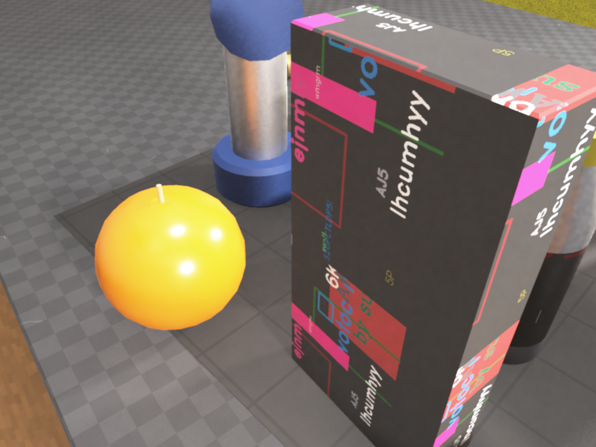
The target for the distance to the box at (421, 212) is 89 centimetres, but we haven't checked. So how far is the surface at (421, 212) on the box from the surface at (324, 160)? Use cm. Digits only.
4.6
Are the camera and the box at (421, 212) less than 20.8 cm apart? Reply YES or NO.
YES
